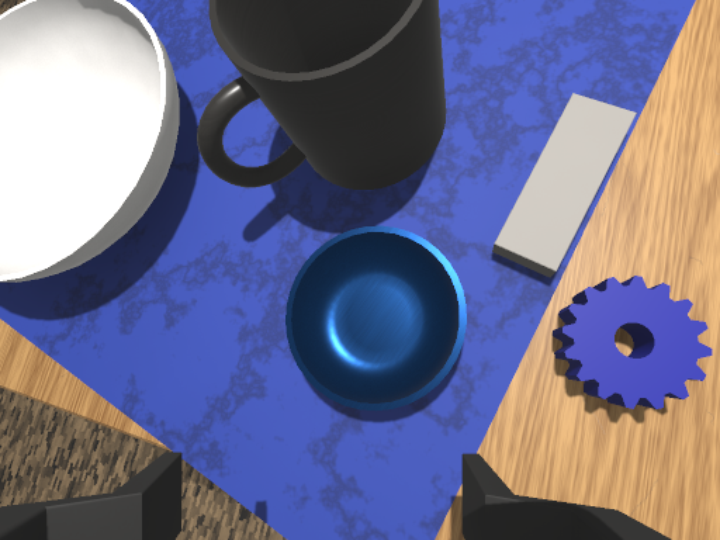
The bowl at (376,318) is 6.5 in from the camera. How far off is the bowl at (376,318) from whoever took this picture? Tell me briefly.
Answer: It's 6.5 in.
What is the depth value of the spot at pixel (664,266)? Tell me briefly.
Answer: Depth: 5.9 in.
